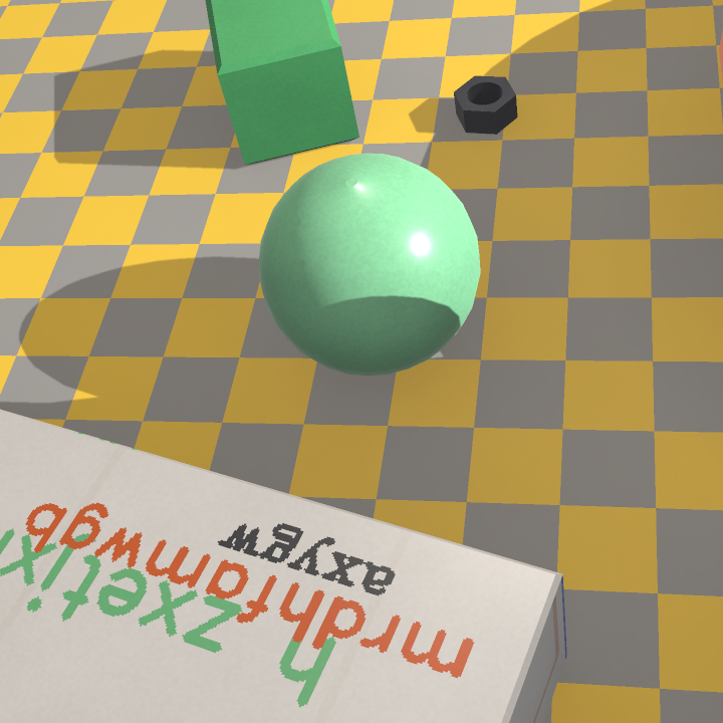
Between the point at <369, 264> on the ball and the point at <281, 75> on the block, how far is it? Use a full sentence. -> The point at <281, 75> on the block and the point at <369, 264> on the ball are 78 millimetres apart.
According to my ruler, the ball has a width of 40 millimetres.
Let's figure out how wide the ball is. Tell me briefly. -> Width-wise, the ball comes in at 40 millimetres.
